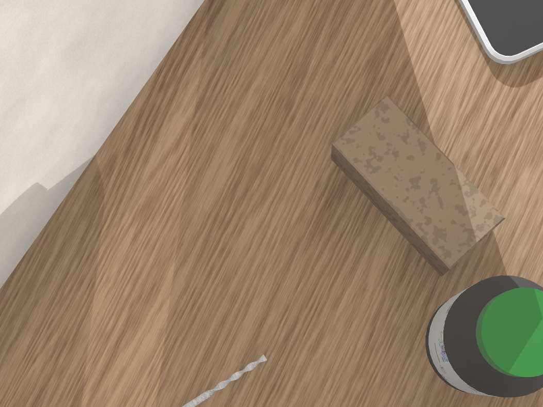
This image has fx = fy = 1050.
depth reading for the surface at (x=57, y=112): 41.4 cm.
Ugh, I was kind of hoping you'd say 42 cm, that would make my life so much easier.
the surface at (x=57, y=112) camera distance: 41.4 cm.
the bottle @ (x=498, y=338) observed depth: 35.1 cm.
